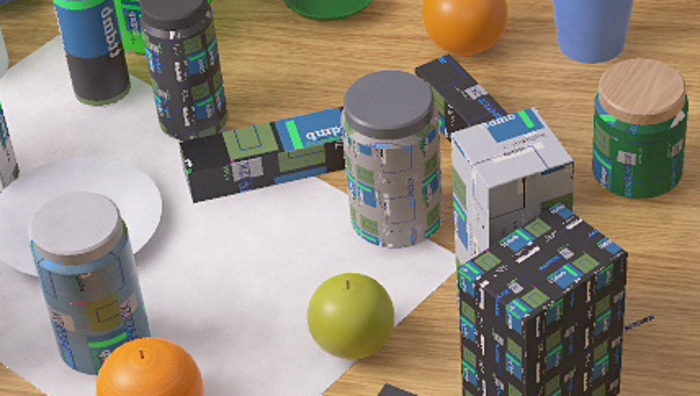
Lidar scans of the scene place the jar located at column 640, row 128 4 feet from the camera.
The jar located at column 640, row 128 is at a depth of 4 feet.
